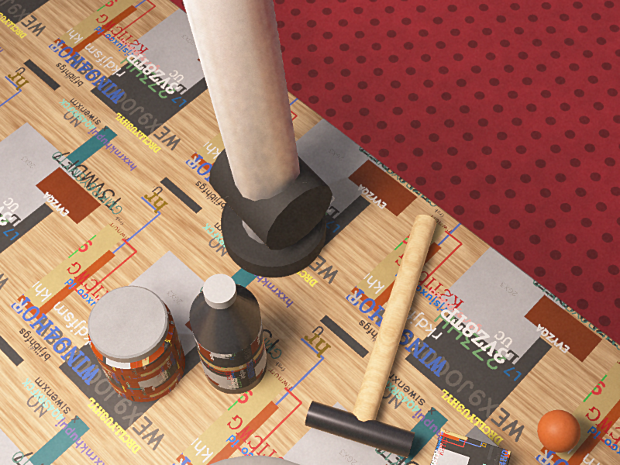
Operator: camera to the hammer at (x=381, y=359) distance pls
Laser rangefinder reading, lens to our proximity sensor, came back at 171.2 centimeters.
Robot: Around 103.2 centimeters.
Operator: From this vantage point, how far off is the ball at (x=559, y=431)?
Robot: Estimated at 97.5 centimeters.
